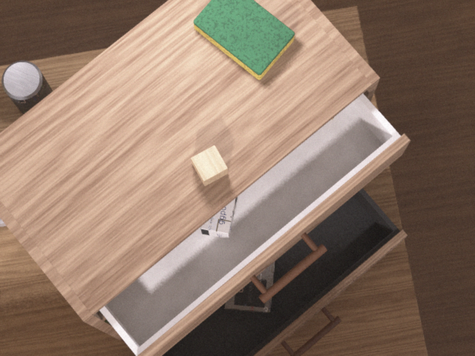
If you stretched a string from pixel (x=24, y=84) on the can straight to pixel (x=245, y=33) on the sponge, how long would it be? 0.56 meters
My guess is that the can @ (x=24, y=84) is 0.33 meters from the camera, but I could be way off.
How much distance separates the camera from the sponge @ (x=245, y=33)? 1.43 meters
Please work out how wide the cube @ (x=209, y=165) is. 0.03 meters
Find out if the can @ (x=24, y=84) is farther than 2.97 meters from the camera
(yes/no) no
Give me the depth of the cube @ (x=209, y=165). 1.39 meters
